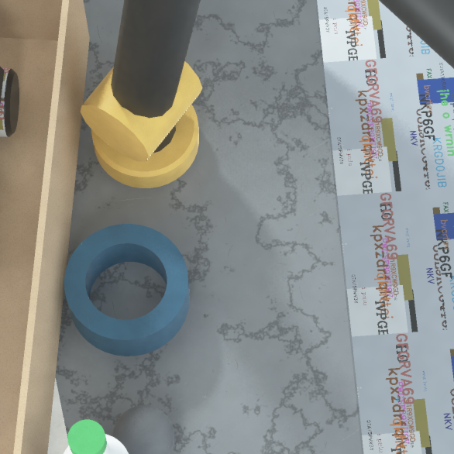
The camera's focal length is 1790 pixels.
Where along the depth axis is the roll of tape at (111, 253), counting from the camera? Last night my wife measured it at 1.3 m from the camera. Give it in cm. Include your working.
Distance from the camera ≈ 130.0 cm (from the question)
So the depth is 130.0 cm.
